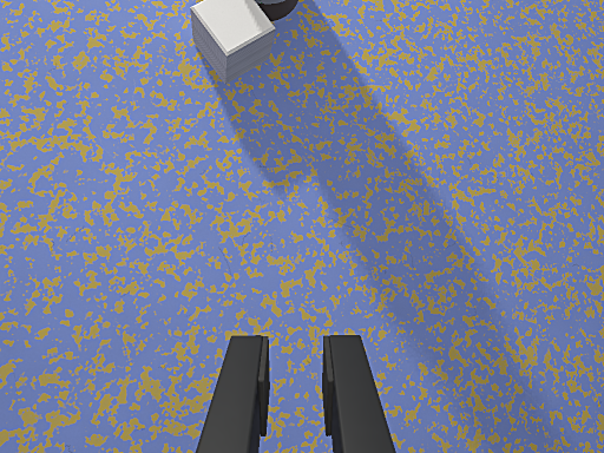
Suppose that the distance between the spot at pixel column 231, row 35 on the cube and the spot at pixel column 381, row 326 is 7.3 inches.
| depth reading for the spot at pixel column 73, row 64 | 9.6 inches |
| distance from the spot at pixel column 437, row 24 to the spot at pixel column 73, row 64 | 9.4 inches |
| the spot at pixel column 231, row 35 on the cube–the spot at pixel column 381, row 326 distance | 7.3 inches |
